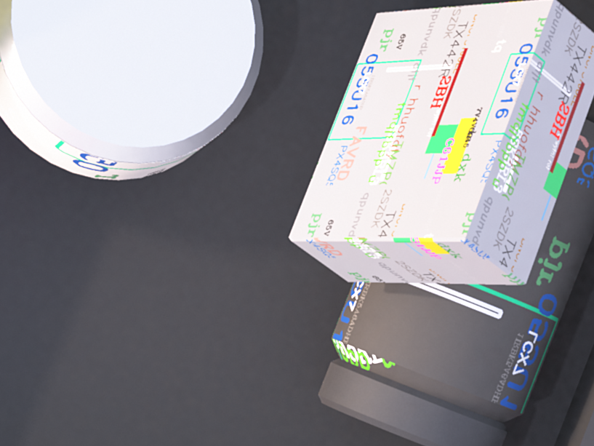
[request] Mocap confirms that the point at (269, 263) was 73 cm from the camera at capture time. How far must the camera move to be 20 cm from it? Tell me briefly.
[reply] That comes to 53 cm.
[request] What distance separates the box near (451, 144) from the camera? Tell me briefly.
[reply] 64.4 cm.
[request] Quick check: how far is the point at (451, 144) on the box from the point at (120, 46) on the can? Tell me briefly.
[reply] It comes to 8.9 cm.
